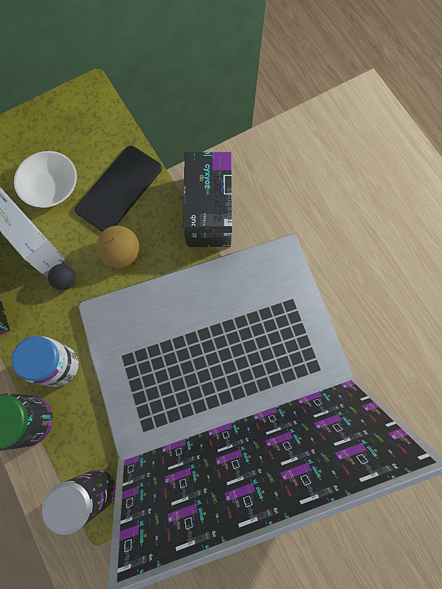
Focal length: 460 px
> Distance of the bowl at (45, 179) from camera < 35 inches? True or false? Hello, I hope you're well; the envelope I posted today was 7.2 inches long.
True.
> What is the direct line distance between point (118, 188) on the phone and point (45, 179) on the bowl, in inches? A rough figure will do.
About 5 inches.
